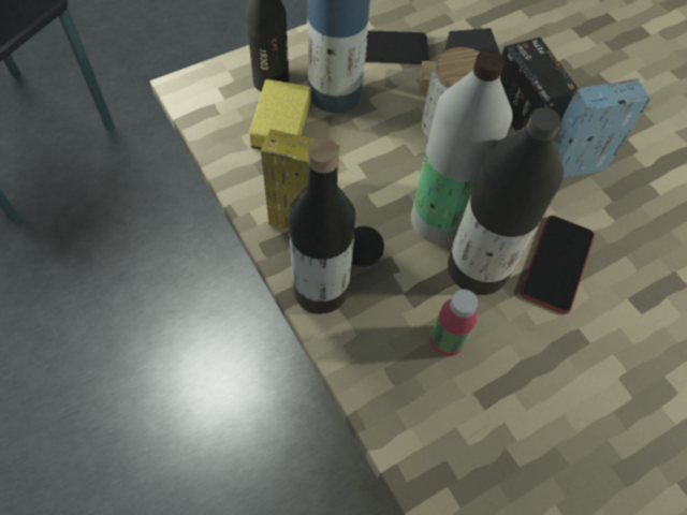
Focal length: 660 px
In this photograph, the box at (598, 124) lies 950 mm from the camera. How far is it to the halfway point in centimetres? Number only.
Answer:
47.5
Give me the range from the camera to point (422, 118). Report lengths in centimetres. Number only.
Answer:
109
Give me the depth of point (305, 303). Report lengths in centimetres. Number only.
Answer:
90.6
